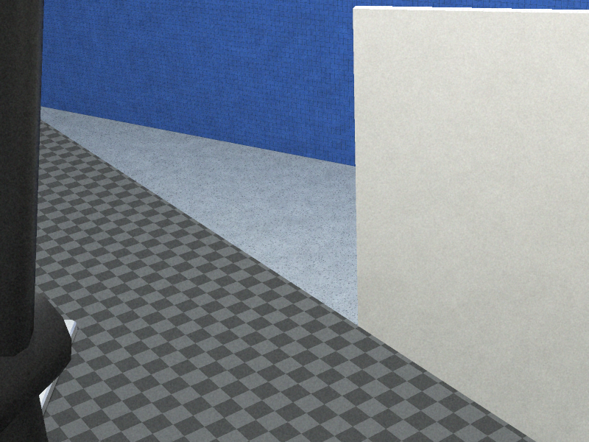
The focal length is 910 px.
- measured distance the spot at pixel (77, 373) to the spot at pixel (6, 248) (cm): 41
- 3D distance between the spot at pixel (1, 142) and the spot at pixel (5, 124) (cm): 1
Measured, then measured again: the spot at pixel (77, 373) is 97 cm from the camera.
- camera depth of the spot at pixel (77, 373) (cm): 97
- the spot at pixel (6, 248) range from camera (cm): 57
